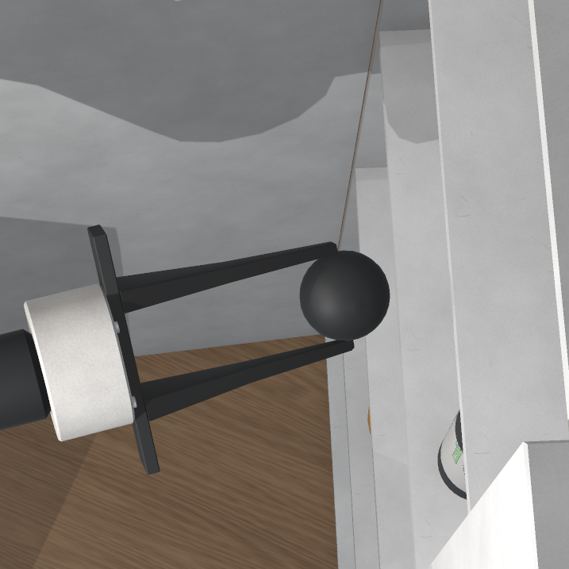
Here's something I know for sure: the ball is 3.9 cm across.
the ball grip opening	3.9 cm
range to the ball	68.6 cm
